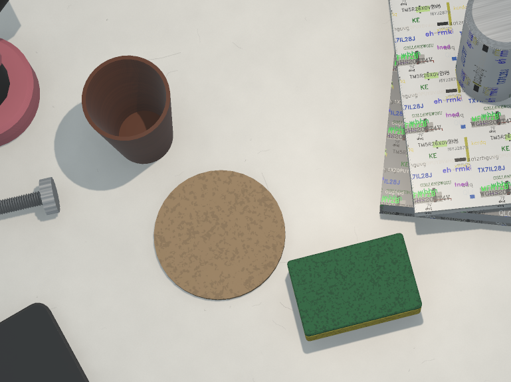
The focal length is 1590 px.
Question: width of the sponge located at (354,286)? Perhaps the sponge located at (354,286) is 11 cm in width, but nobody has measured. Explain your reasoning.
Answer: Depth: about 119.6 cm
Edges: (345, 247), (365, 326)
Size in pixels = sqrt((365 - 345)^2 + (326 - 247)^2) = 81 px
True size = depth * size in pixels / focal length = 119.6 * 81 / 1590 = 6.1 cm
